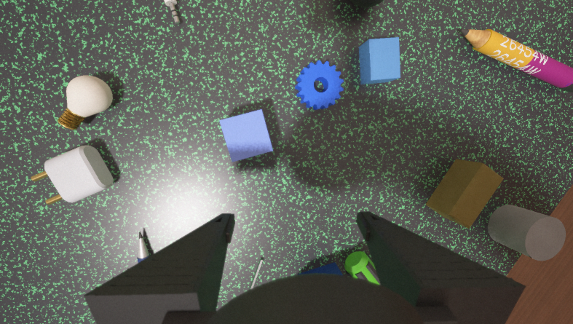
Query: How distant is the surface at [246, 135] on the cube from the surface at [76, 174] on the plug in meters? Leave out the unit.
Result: 0.121
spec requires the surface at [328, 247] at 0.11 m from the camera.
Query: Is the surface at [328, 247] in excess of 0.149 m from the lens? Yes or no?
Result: Yes
